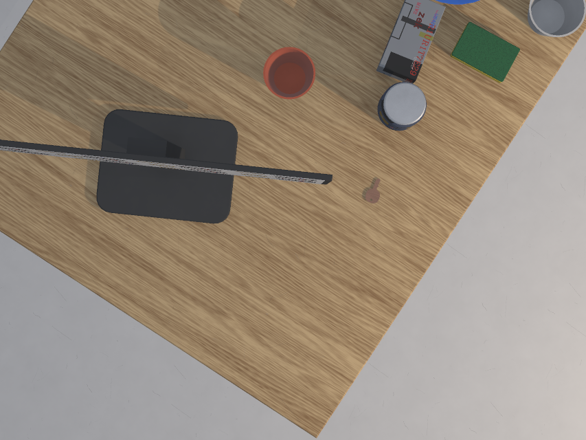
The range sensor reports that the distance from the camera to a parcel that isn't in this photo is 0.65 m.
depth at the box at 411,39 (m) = 1.87
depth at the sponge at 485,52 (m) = 1.91
